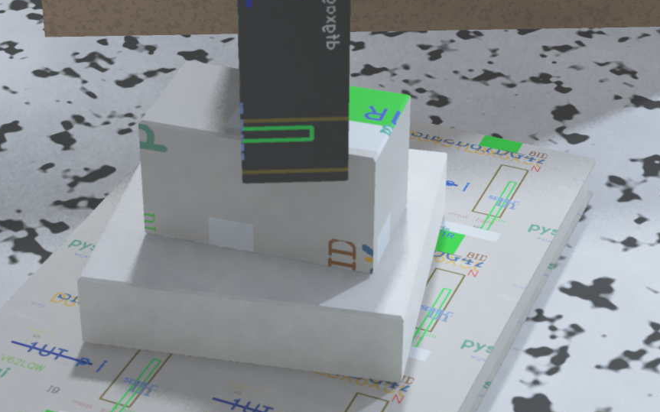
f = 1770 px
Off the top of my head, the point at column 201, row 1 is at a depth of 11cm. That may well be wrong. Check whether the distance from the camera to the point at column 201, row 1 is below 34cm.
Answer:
No
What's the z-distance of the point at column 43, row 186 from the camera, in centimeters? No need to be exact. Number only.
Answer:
58
